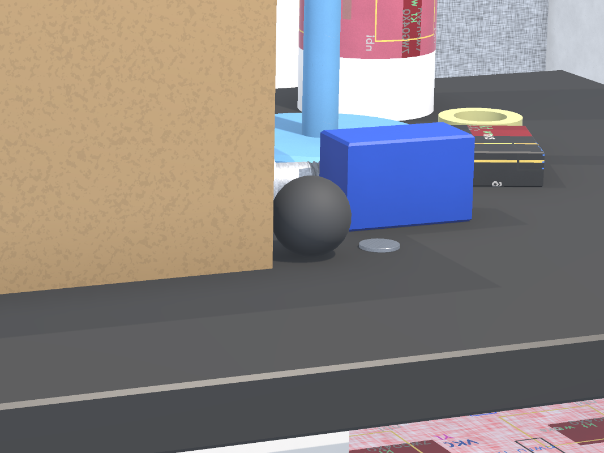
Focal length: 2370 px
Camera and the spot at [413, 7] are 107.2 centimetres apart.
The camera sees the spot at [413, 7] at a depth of 107.2 centimetres.
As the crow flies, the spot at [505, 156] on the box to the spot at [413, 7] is 14.2 centimetres.
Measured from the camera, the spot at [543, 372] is 75 centimetres away.
